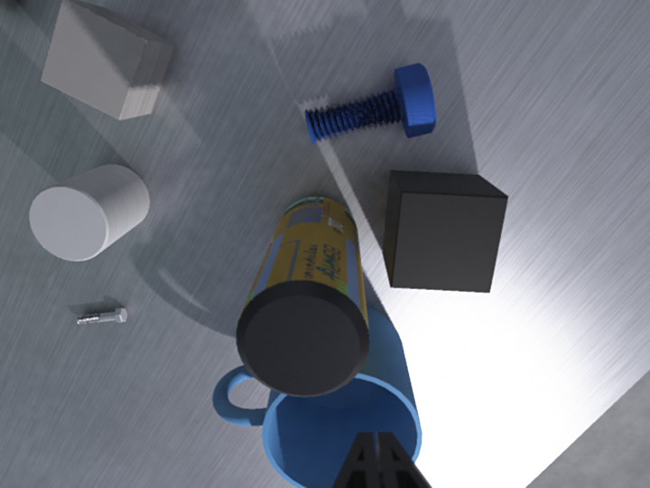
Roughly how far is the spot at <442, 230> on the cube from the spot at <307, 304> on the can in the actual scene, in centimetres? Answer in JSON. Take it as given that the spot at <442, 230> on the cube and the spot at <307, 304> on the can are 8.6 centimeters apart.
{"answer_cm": 8.6}
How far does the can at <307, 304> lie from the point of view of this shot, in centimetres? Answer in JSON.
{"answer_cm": 14.3}
